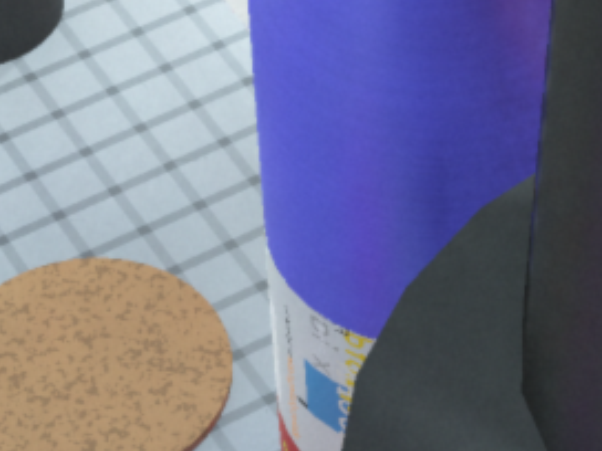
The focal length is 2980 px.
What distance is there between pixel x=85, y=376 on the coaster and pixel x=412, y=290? 30.6 cm
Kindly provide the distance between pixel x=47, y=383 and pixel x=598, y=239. 39.5 cm
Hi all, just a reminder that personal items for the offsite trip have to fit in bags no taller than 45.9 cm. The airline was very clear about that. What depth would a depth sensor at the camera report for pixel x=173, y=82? 100.9 cm
